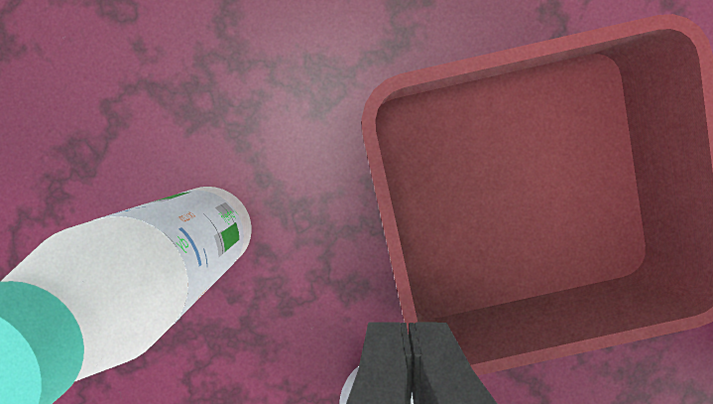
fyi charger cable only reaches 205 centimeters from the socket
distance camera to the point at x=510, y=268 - 21.9 centimeters
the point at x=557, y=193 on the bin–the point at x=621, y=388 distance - 11.7 centimeters
